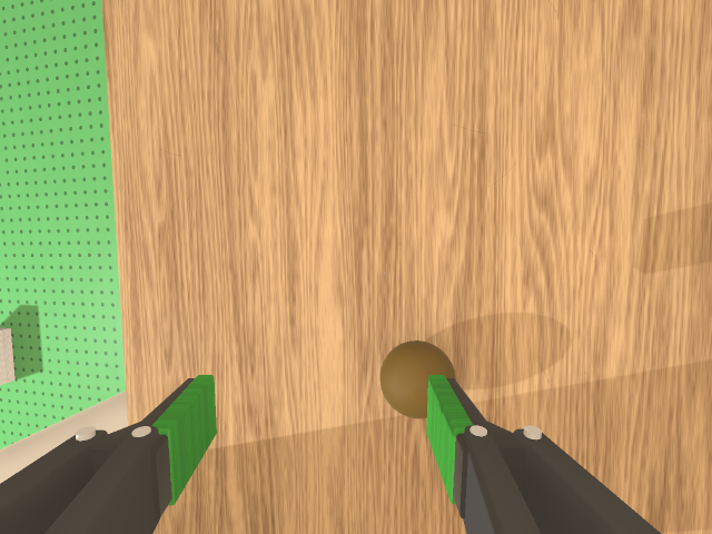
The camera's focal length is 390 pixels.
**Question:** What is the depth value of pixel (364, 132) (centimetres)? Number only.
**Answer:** 22.3

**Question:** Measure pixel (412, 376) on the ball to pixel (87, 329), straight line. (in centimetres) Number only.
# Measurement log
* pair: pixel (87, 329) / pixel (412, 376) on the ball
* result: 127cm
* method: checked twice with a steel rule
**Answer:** 127

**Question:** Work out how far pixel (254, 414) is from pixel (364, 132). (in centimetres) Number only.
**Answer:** 19.1

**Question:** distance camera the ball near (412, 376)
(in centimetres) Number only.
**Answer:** 18.8

